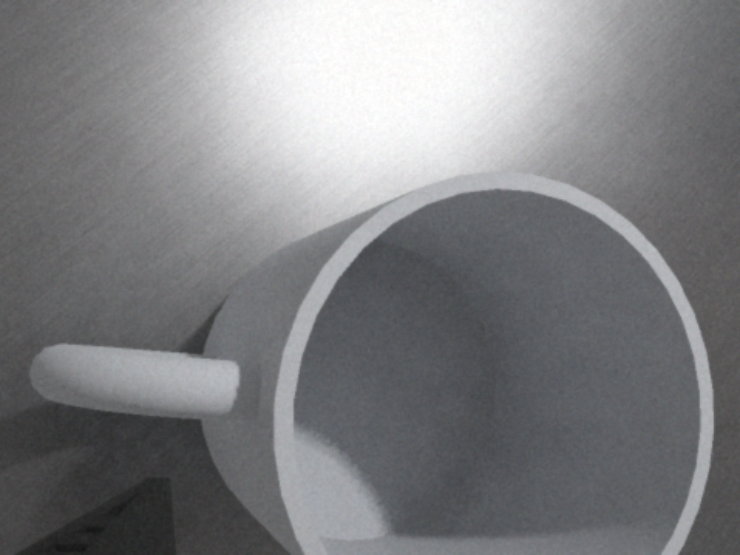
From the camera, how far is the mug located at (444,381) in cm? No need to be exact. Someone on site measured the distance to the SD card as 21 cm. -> 22 cm
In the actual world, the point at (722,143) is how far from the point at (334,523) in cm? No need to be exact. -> 17 cm
